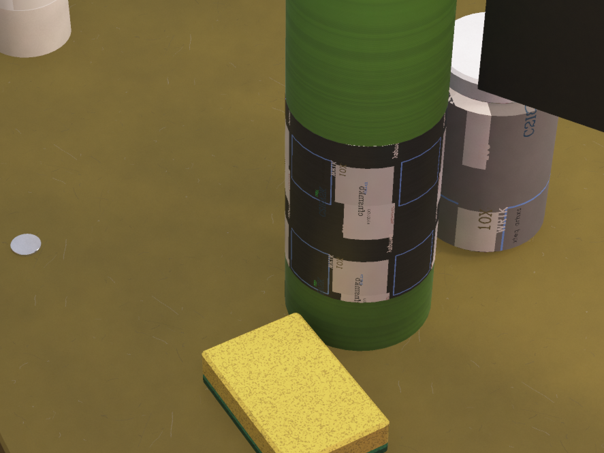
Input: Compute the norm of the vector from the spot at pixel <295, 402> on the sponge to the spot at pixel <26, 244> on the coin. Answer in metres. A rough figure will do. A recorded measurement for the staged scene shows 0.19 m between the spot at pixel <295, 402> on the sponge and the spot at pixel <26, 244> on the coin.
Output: 0.19 m
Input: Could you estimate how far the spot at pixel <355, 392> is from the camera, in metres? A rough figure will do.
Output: 0.79 m
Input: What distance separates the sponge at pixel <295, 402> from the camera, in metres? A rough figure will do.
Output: 0.78 m
